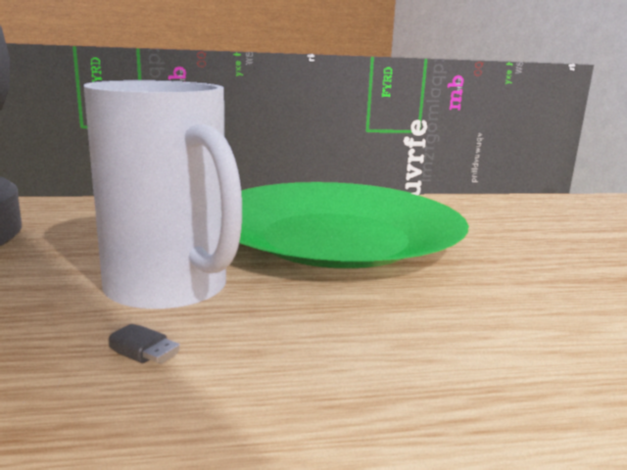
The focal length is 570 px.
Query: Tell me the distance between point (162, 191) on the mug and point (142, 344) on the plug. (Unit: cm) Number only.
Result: 7.7
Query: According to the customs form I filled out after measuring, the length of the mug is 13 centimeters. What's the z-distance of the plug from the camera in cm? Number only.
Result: 24.8
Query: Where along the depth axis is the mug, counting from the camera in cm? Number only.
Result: 28
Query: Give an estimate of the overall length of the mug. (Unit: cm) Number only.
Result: 13
